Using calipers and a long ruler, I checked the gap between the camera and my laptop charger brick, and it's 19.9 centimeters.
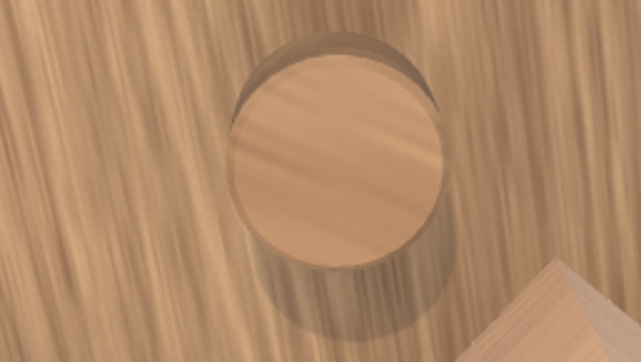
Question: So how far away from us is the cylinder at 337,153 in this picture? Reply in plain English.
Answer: The camera sees the cylinder at 337,153 at a depth of 20.1 centimeters.

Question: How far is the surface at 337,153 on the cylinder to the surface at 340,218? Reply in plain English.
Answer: As the crow flies, the surface at 337,153 on the cylinder to the surface at 340,218 is 1 centimeter.

